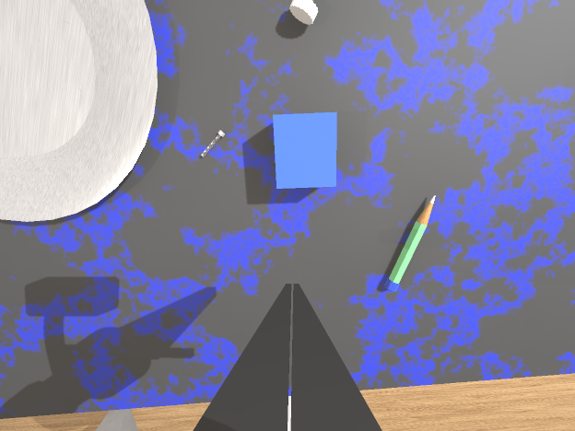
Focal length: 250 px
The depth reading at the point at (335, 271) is 245 millimetres.
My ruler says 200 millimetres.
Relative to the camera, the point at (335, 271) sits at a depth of 200 millimetres.
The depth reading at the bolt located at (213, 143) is 175 millimetres.
